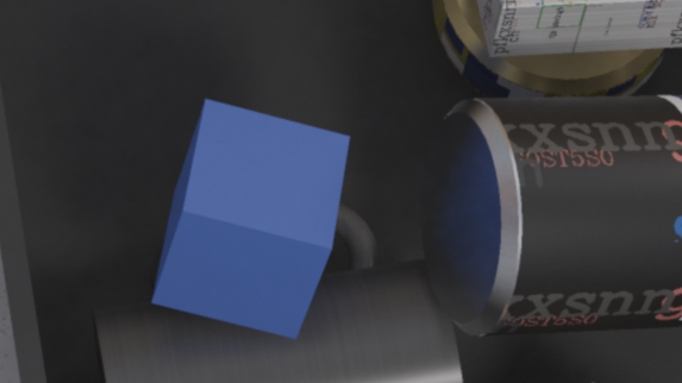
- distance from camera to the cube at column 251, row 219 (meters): 0.993
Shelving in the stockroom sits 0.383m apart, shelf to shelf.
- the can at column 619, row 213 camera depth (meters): 0.988
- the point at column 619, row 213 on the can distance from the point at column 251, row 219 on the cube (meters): 0.112
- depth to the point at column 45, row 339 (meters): 1.093
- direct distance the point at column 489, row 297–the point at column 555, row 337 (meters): 0.119
